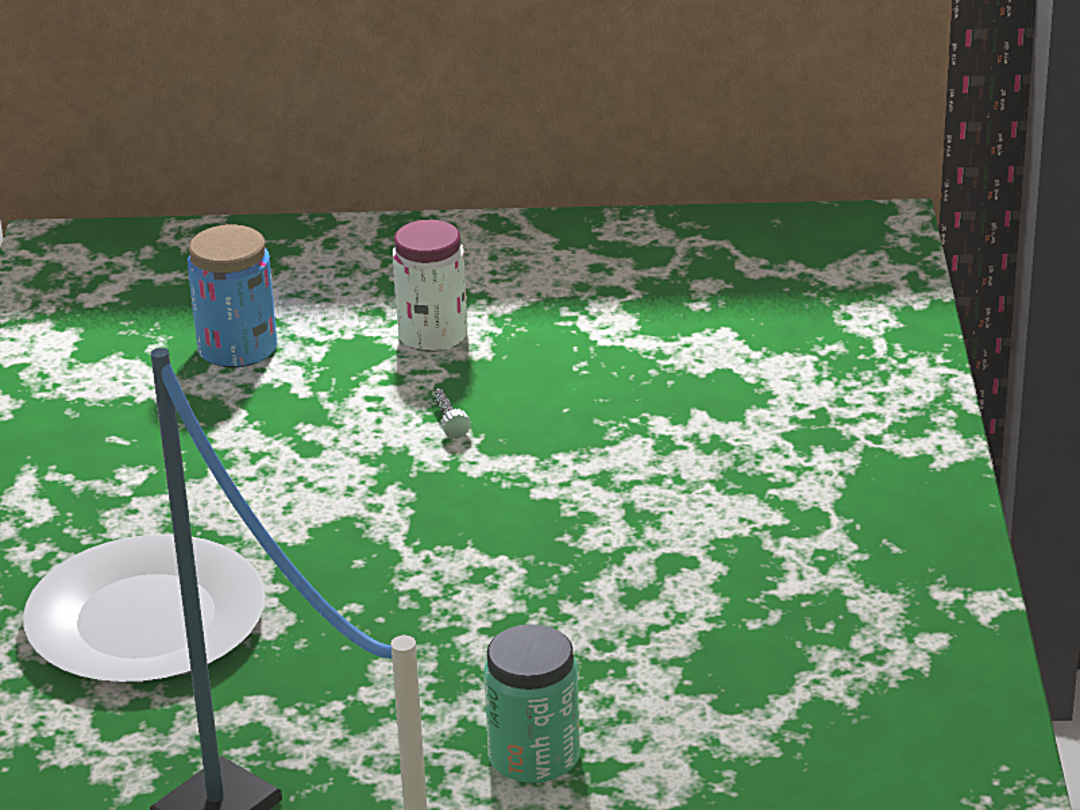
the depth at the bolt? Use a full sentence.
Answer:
The range from the camera to the bolt is 2.75 m.
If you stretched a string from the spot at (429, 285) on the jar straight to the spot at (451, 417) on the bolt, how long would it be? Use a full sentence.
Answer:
The Euclidean distance from the spot at (429, 285) on the jar to the spot at (451, 417) on the bolt measures 0.17 m.
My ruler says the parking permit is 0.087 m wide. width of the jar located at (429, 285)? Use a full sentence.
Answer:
Width-wise, the jar located at (429, 285) comes in at 0.07 m.
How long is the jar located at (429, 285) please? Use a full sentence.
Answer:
The overall length of the jar located at (429, 285) works out to 0.14 m.
